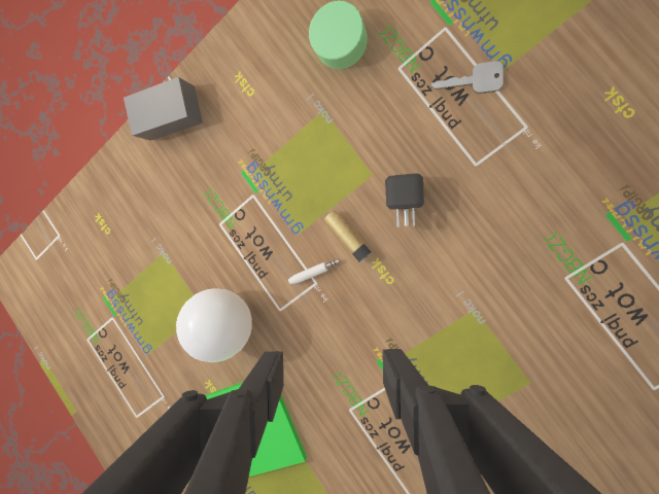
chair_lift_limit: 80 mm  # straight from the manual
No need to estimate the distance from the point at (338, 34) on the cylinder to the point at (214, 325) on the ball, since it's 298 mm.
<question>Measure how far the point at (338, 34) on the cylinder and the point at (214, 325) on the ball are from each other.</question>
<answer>298 mm</answer>
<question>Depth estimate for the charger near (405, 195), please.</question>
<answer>Roughly 334 mm</answer>
